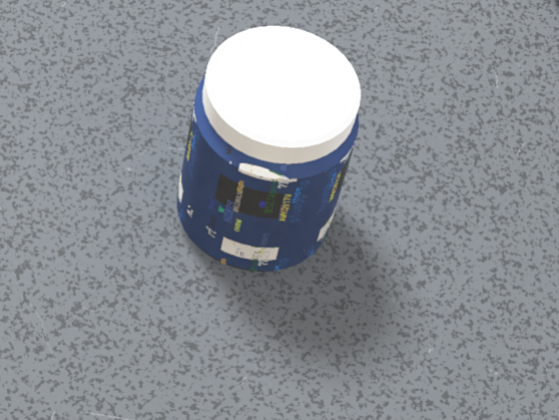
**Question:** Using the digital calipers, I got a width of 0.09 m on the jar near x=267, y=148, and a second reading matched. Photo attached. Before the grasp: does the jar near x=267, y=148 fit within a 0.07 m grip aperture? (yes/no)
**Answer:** No

